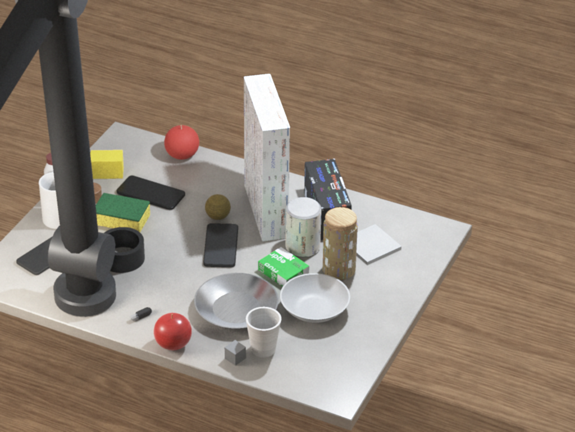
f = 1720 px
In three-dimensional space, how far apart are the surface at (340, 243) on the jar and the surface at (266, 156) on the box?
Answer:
0.24 m
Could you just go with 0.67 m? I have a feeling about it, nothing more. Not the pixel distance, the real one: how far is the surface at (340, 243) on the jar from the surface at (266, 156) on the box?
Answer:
0.24 m
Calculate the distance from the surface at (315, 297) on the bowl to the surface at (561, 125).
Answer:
1.78 m
